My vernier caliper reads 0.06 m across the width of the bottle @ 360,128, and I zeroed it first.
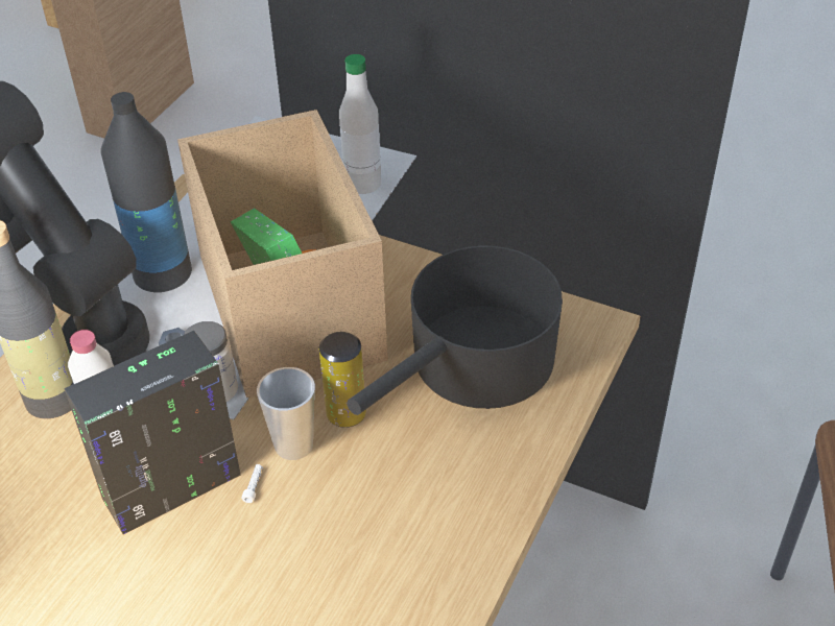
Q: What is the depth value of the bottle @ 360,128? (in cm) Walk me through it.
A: Actual span ≈ 6.0 cm (your figure)
Edge pixels: (340, 125), (378, 123)
Apparent span = sqrt((378 - 340)^2 + (125 - 123)^2) = 38 px
Focal length ≈ 1180 px
Distance = focal length * actual span / apparent span = 1180 * 6.0 / 38 = 186.3 cm
